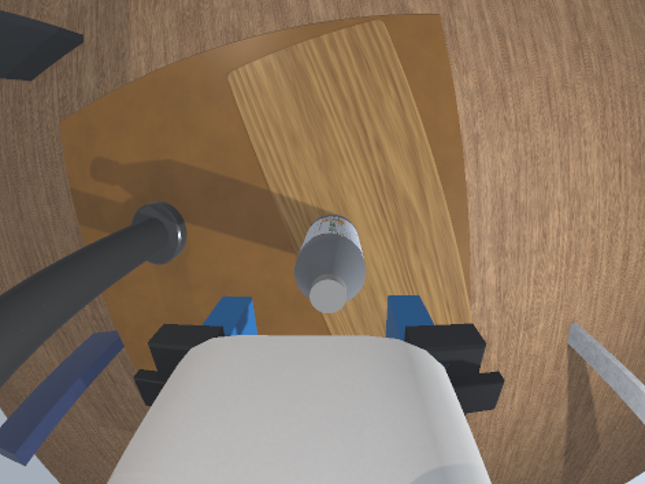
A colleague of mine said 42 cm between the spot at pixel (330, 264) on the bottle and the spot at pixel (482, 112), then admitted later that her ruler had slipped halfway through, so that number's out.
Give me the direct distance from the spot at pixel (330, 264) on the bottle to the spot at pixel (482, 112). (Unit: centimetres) 130.8
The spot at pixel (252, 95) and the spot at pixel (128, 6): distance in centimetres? 157.6
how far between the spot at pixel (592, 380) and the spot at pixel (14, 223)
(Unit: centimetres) 421.4
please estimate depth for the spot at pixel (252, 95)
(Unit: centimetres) 38.1
